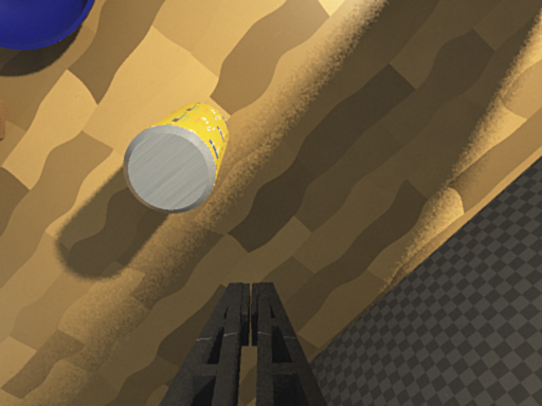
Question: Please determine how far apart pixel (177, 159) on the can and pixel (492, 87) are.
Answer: 288 mm.

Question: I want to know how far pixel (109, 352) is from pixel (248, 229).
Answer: 207 mm.

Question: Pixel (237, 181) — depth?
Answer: 368 mm.

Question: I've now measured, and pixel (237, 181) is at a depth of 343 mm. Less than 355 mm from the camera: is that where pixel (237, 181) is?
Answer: Yes.

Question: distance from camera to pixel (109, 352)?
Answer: 397 mm.

